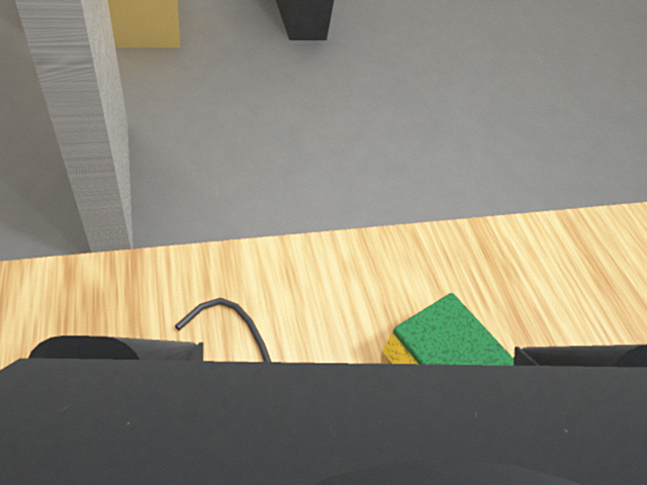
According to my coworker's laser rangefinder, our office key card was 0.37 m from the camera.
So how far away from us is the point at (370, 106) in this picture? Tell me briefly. Roughly 1.826 m from the viewpoint.
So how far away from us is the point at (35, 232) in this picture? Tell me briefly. 1.31 m or so.
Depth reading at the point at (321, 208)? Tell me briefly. Around 1.511 m.
